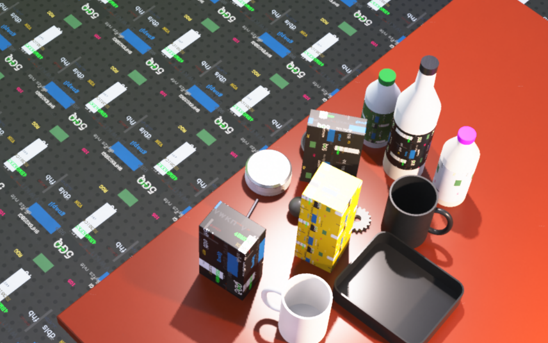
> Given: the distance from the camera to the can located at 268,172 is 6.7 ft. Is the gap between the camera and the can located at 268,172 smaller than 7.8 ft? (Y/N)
Y
